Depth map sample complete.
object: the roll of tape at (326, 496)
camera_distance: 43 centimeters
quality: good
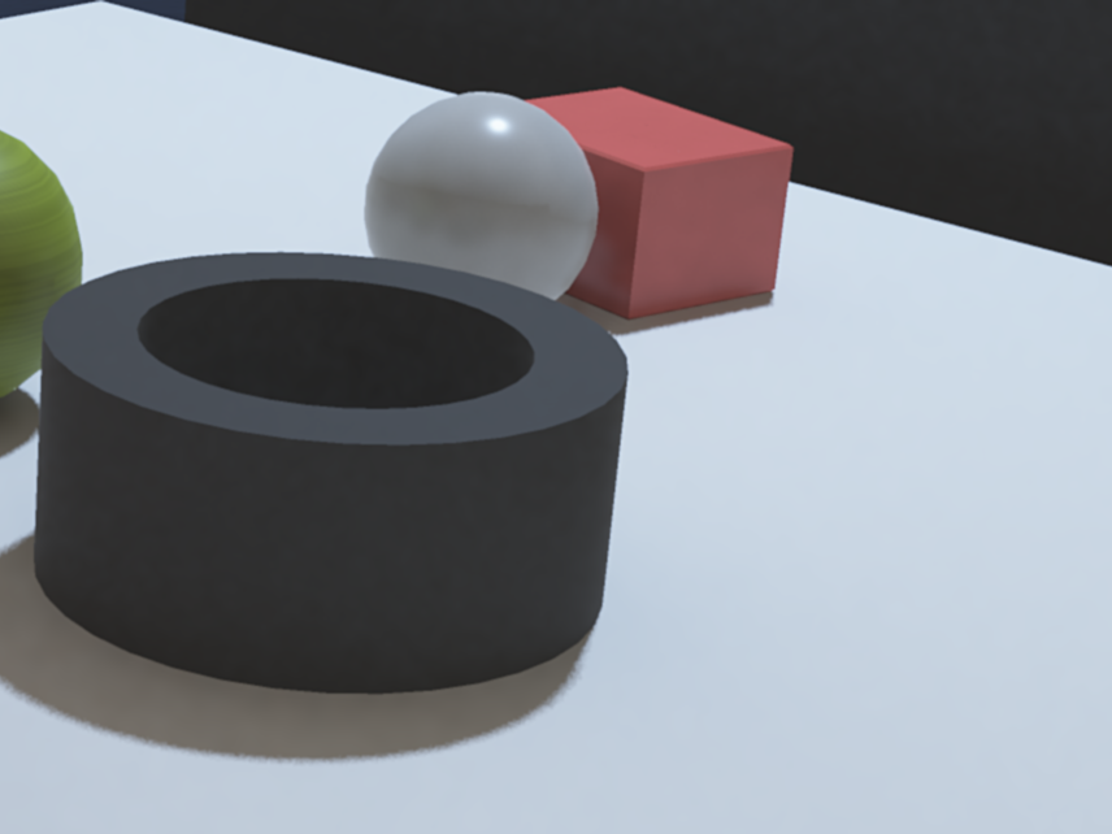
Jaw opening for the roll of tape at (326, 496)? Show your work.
Depth = 43.0 cm (from the question)
Endpoints: (37, 449), (613, 497)
Apparent span = √((613 − 37)² + (497 − 449)²) = 578 px
Focal length ≈ 3080 px
True span = depth × apparent span / focal length = 43.0 × 578 / 3080 = 8.1 cm
